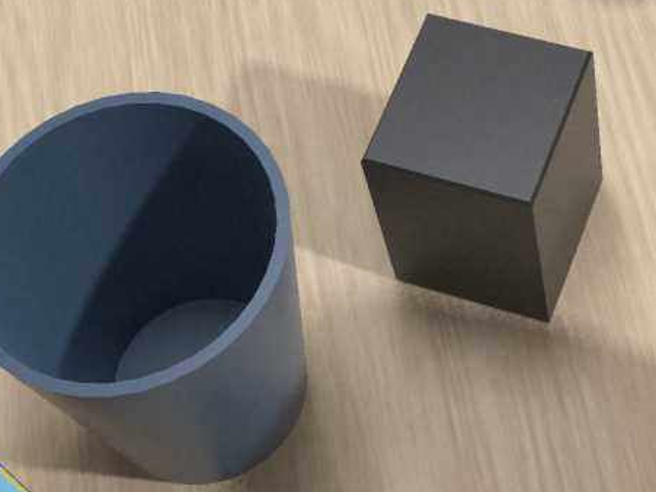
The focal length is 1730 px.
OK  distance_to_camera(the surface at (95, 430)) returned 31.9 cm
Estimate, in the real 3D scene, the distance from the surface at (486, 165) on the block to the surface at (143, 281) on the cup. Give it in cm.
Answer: 8.1 cm
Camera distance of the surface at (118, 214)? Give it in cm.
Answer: 34.1 cm
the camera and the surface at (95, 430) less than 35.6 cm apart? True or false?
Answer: True
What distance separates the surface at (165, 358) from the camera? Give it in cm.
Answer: 36.2 cm
